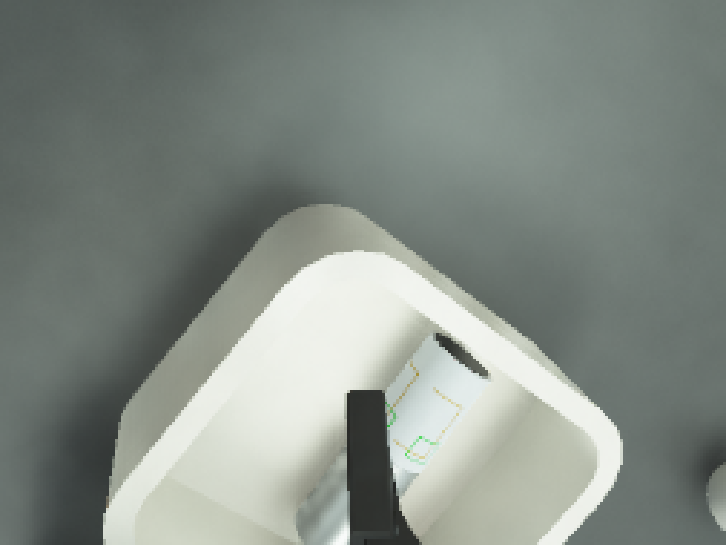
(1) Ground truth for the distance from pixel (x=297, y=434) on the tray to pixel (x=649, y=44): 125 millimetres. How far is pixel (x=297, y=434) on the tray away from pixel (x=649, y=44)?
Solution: 125 millimetres
